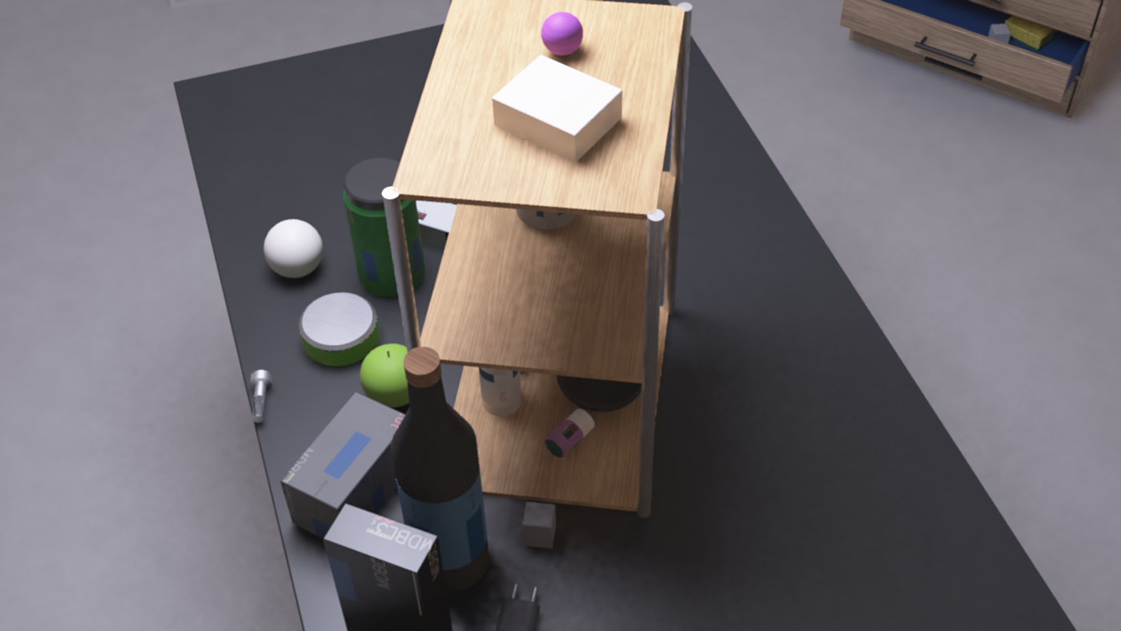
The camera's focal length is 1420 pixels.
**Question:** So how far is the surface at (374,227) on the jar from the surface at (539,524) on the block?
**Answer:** approx. 38 cm

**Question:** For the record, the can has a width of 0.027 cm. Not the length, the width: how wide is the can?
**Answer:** I think there's been a mix-up: it looks like 8 cm, not 0.027 cm.

